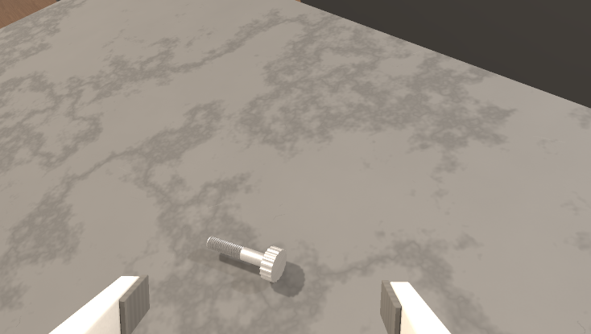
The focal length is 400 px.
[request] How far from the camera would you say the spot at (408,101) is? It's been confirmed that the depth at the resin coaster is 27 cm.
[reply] Looks like 31 cm.
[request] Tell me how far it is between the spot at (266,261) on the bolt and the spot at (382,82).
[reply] My estimate is 19 cm.
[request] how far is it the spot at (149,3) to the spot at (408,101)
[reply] Somewhere around 39 cm.
